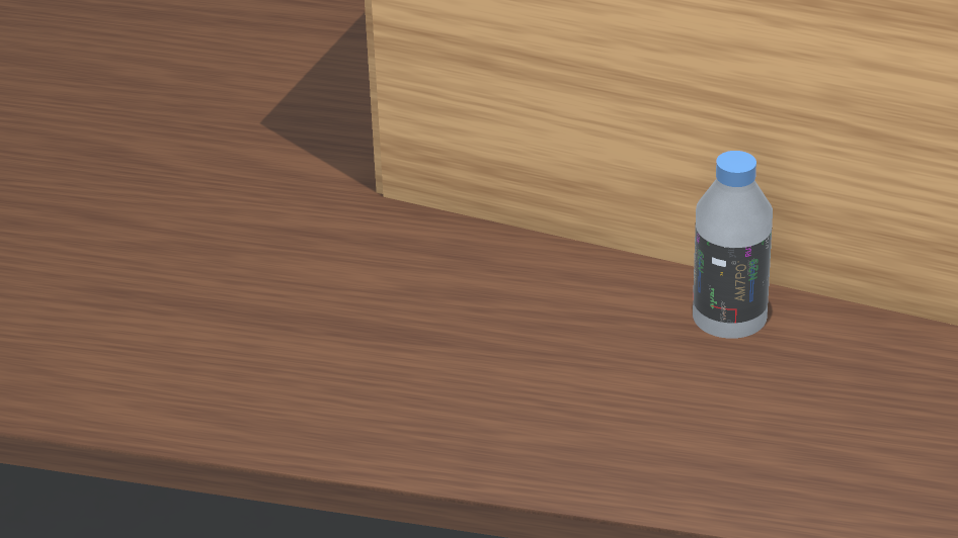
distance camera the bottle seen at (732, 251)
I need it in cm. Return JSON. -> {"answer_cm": 165}
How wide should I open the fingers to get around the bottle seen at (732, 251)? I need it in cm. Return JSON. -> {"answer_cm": 6}
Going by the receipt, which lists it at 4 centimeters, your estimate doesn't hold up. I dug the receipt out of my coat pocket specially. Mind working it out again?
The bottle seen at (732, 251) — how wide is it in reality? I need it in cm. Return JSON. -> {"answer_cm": 4}
